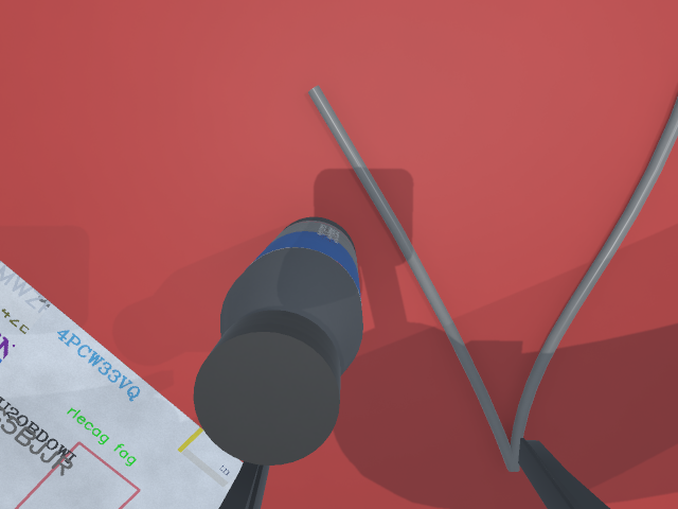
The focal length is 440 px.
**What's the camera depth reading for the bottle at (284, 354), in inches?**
3.4 inches

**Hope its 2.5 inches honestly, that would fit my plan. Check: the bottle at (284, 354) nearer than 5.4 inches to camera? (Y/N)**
Y

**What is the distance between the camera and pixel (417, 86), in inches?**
8 inches

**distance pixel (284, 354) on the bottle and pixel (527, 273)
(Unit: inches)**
6.8 inches

